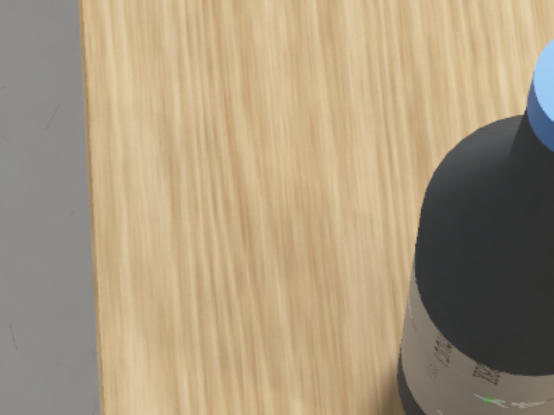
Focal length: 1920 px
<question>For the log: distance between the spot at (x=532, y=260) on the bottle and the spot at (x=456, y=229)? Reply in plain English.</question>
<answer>Roughly 0.029 meters.</answer>
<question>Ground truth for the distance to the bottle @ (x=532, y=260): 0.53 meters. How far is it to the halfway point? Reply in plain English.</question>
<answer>That comes to 0.265 meters.</answer>
